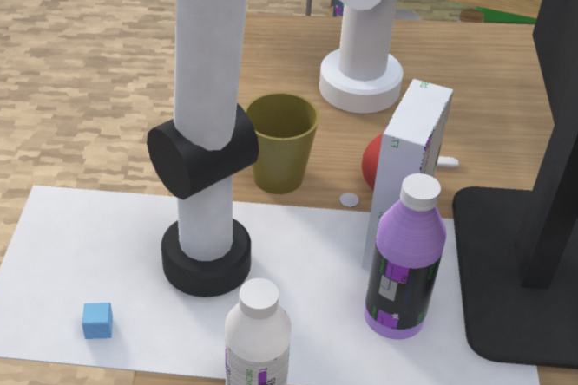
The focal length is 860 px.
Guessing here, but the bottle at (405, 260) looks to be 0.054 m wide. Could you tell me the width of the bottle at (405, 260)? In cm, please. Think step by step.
Distance from the camera ≈ 71.7 cm
Endpoints: (374, 248), (439, 264)
Apparent size = sqrt((439 - 374)^2 + (264 - 248)^2) = 67 px
Actual size = distance from the camera * apparent size / focal length = 71.7 * 67 / 860 = 5.6 cm
